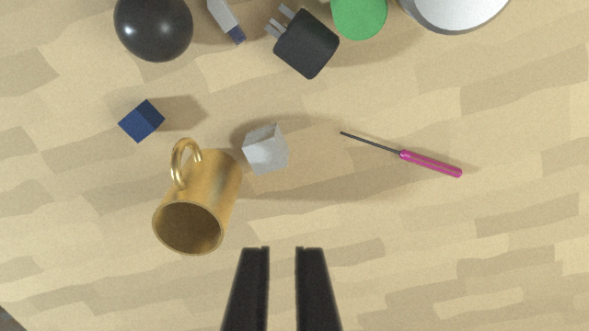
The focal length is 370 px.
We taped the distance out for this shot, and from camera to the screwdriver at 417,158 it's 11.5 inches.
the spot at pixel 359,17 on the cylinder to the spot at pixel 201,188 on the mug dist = 5.9 inches.
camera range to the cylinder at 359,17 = 7.7 inches.
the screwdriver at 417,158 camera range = 11.5 inches.
